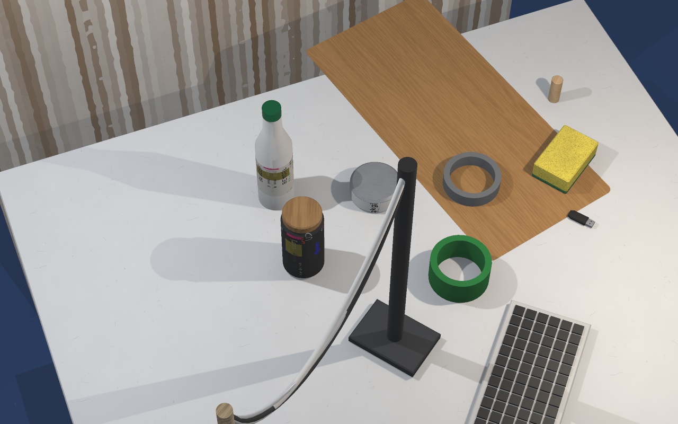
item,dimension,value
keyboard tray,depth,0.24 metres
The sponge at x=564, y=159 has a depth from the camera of 2.29 metres.
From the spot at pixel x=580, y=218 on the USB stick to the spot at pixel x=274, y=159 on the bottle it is 0.52 metres.
